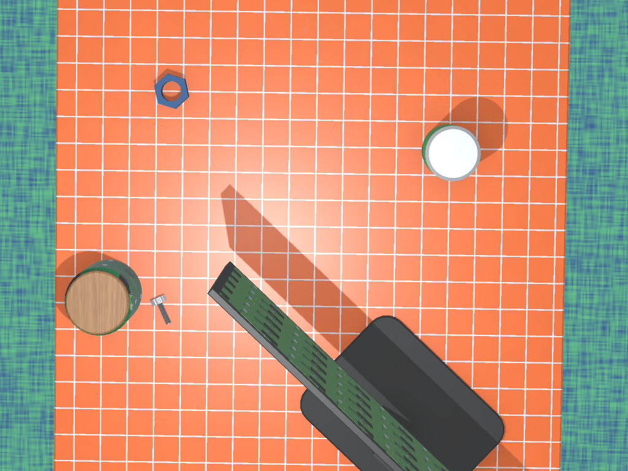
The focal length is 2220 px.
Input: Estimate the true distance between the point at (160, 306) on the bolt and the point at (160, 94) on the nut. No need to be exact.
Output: Roughly 0.3 m in a straight line.
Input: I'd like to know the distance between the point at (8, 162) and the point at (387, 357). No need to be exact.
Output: They're about 1.1 m apart.
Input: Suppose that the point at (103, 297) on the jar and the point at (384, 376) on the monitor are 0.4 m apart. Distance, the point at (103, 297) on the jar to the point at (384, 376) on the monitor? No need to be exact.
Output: 0.4 m
